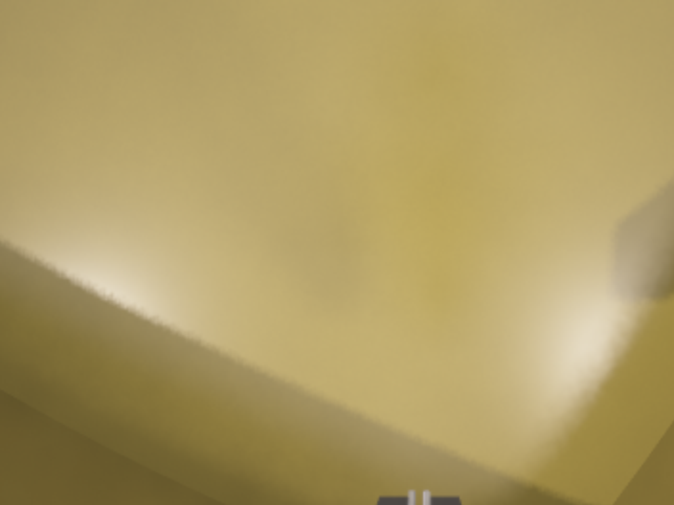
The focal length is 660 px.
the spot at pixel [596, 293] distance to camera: 4.5 in
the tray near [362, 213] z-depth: 4.6 in
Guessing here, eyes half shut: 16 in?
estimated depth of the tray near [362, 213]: 4.6 in
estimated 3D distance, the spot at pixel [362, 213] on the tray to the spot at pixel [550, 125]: 1.4 in
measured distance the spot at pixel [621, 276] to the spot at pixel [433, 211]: 1.4 in
